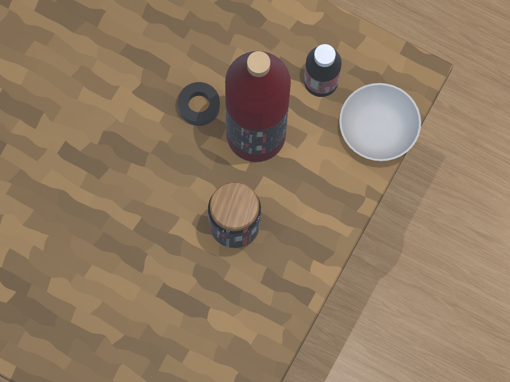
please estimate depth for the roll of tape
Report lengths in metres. approx. 2.46 m
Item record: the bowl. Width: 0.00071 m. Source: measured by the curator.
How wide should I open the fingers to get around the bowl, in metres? I think there's been a mix-up: it looks like 0.12 m, not 0.00071 m.
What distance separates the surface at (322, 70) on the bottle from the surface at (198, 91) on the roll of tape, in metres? approx. 0.19 m
